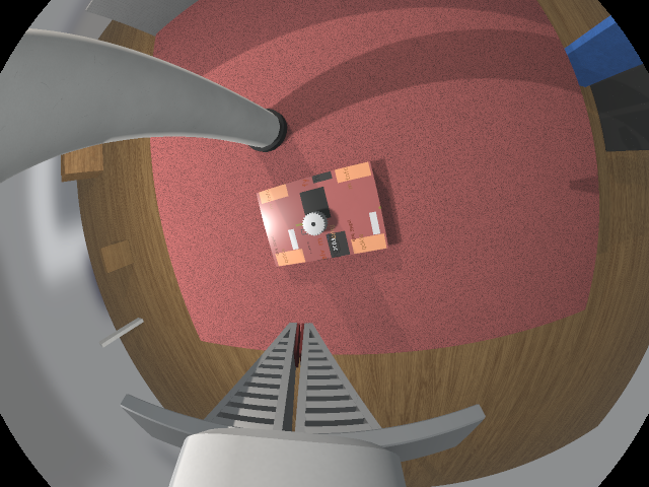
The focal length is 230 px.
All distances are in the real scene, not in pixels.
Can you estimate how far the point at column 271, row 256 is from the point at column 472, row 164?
17.5 inches
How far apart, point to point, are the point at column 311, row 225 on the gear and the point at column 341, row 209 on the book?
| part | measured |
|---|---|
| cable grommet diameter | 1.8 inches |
2.3 inches
